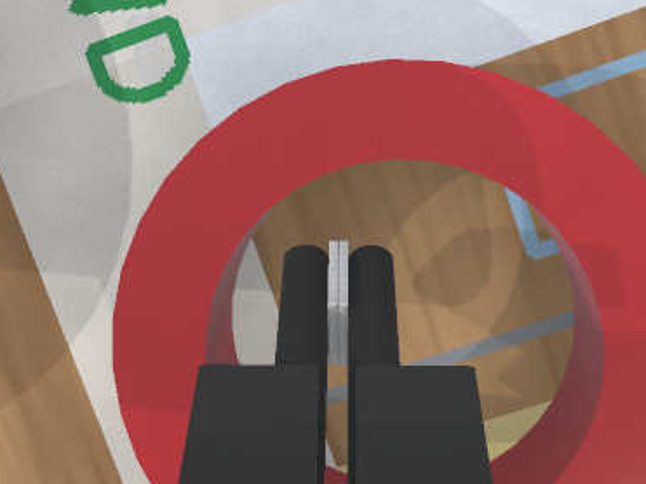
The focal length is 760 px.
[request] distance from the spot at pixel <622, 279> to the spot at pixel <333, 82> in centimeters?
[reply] Around 6.5 cm
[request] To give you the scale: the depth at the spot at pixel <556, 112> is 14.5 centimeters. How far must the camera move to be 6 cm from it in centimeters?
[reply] 8.5 cm
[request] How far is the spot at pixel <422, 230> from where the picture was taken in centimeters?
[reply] Around 17.8 cm
